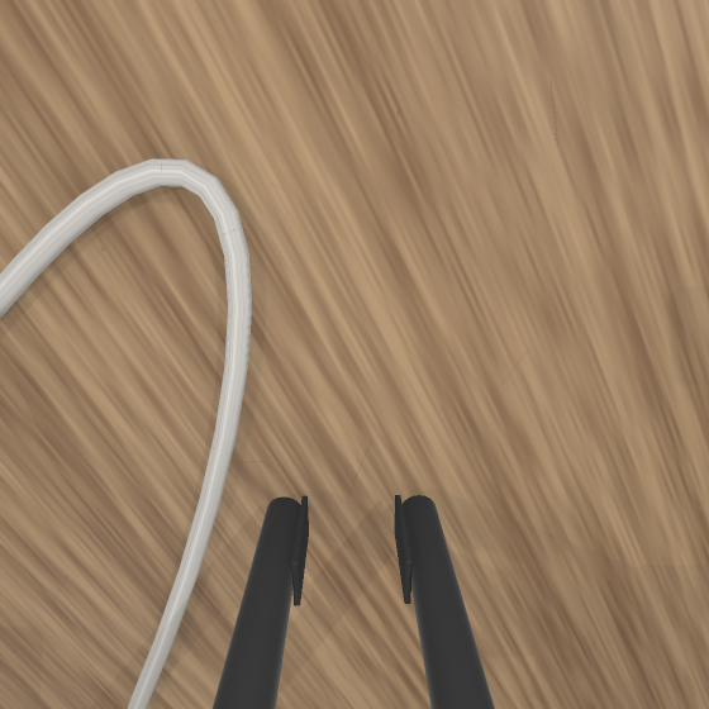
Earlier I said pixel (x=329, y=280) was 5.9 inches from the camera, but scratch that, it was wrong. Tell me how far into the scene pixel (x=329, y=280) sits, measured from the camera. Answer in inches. approx. 5.1 inches
